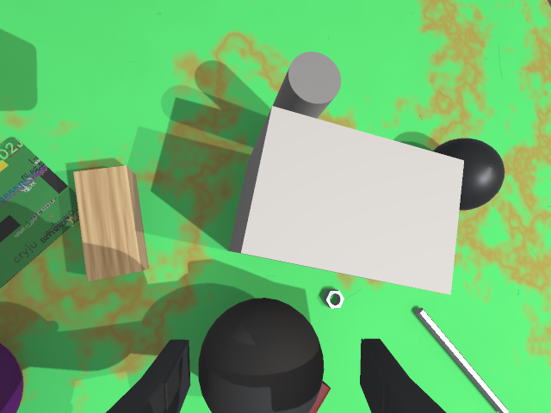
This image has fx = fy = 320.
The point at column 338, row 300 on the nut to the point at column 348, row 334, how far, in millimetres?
21
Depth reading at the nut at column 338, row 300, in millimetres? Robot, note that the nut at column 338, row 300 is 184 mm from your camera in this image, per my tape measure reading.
184
